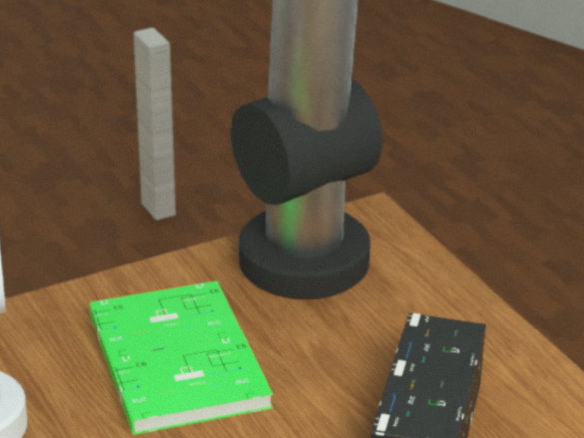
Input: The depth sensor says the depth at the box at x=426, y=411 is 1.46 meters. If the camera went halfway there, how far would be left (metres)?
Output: Going by the figure you gave, it's 0.73 meters.
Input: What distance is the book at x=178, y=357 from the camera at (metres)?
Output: The camera is 1.61 meters from the book at x=178, y=357.
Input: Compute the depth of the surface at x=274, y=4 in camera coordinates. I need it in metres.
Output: That's 1.6 meters.
